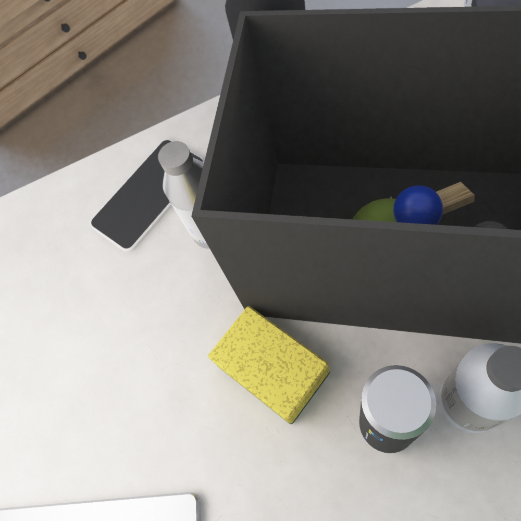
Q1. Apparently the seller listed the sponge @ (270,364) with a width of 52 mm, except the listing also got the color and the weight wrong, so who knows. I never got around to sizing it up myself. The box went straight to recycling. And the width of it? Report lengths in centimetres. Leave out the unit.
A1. 6.6

